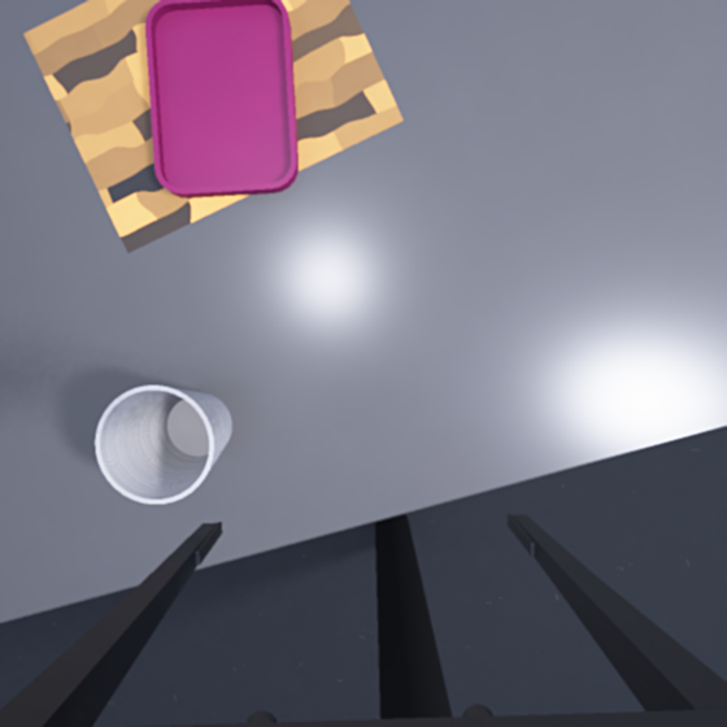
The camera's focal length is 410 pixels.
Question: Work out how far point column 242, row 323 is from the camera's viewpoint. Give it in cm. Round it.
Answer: about 36cm

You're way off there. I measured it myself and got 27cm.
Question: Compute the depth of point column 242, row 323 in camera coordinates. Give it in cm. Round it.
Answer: 27cm

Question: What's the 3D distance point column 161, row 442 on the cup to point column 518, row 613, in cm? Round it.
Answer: about 82cm

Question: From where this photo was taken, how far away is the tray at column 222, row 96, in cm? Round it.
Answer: about 26cm

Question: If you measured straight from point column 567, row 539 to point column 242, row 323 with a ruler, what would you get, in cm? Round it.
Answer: about 80cm

